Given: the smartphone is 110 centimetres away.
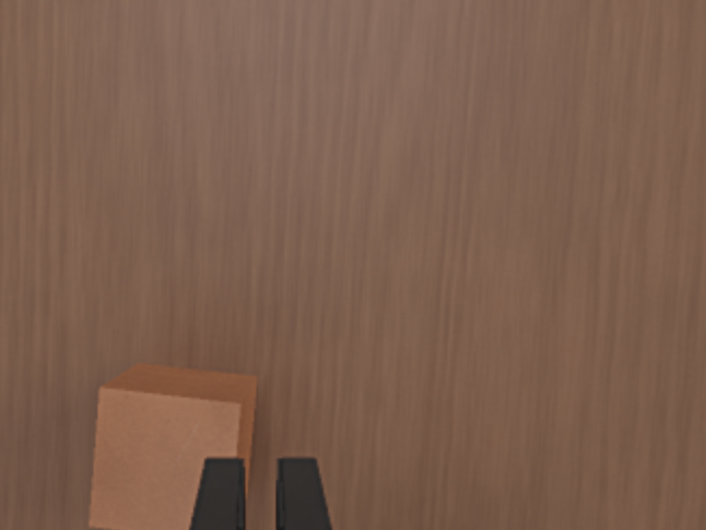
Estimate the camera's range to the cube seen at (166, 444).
20.2 centimetres
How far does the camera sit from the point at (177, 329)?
24 centimetres
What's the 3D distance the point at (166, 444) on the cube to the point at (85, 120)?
10.7 centimetres
